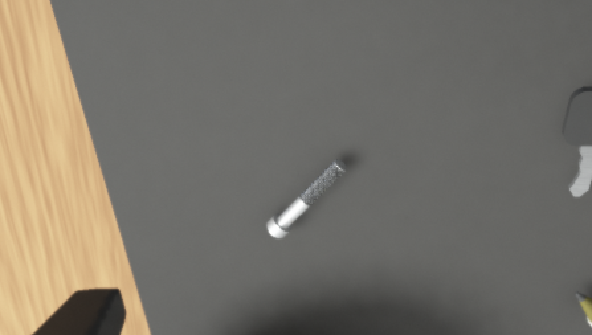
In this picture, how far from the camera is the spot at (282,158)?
Close to 224 mm.

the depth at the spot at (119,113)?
About 221 mm.

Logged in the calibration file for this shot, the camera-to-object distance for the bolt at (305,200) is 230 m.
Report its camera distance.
About 226 mm, going by the photo. Is 230 m a typo?

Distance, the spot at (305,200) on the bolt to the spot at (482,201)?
roughly 60 mm

